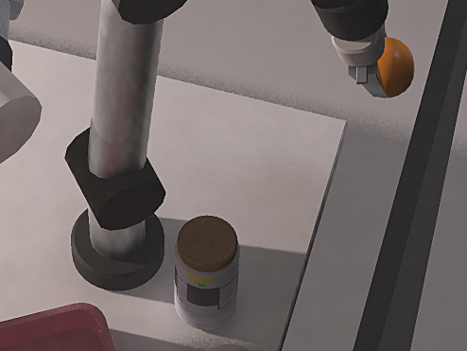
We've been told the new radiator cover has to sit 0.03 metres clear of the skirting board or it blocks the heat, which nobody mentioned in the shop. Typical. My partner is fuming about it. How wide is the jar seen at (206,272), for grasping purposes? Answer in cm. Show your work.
Depth ≈ 214.3 cm
Edge pixels: (175, 272), (237, 272)
Size in the image = 237 − 175 = 62 px
Focal length ≈ 1980 px
True size = depth × size in the image / focal length = 214.3 × 62 / 1980 = 6.7 cm
